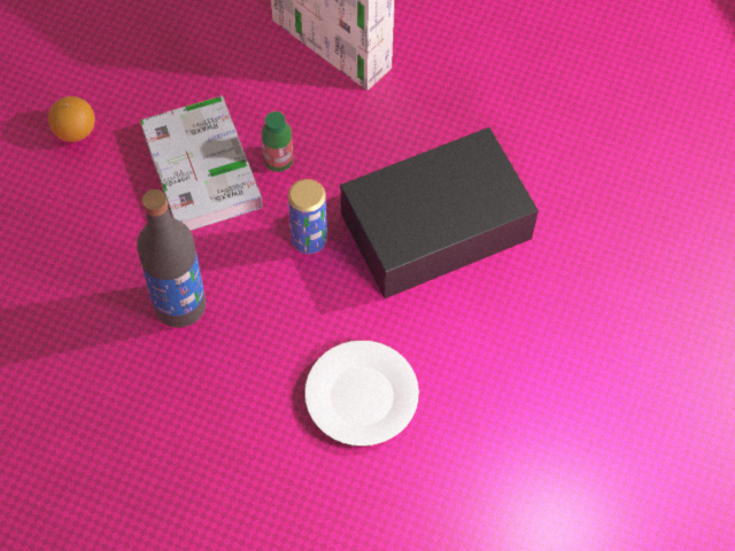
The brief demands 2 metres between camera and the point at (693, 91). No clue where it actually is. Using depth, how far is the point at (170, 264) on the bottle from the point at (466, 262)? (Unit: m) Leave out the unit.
0.5
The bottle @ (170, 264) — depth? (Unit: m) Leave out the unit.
1.9
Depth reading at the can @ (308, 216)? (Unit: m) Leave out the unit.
2
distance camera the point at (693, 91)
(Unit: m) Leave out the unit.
2.3
